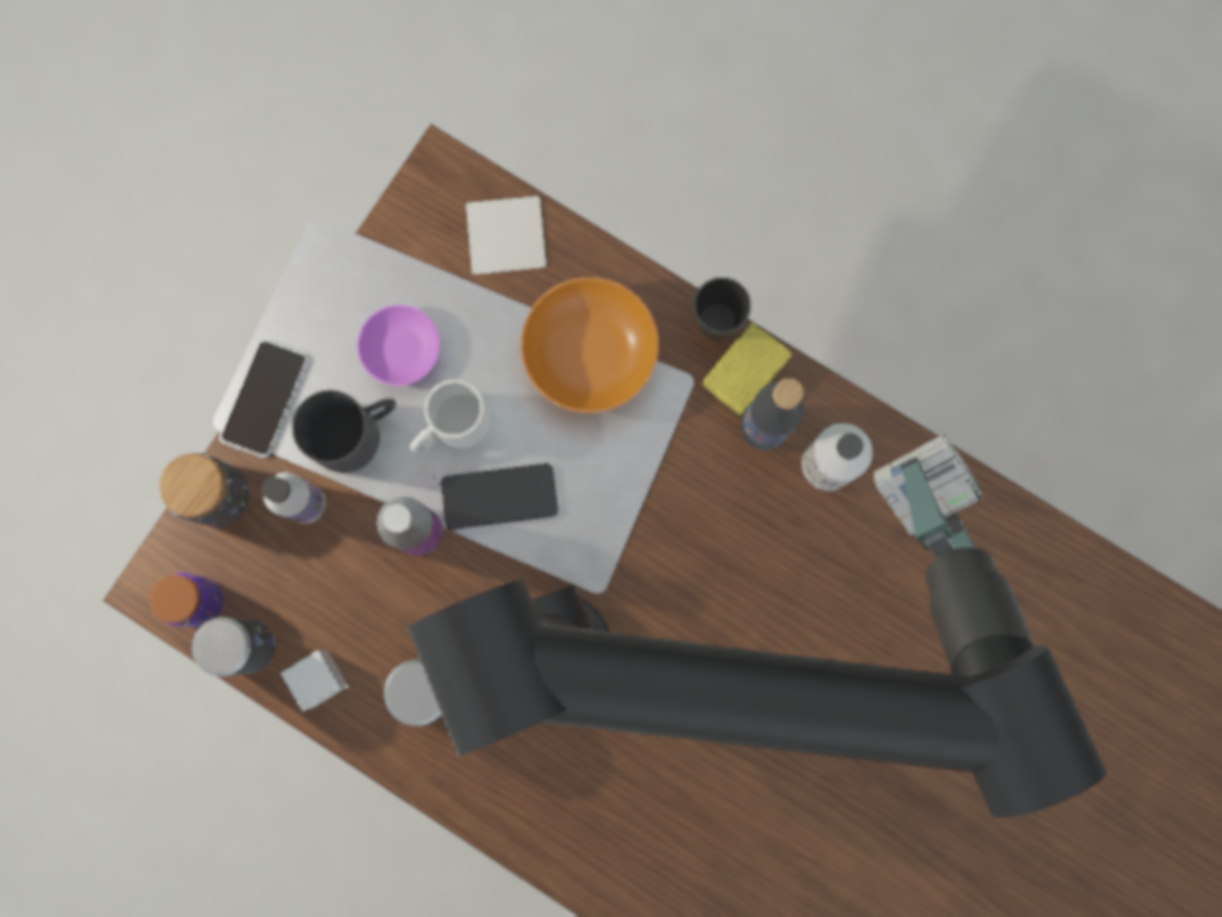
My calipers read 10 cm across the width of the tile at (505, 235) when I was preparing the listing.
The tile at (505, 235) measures 10 cm across.
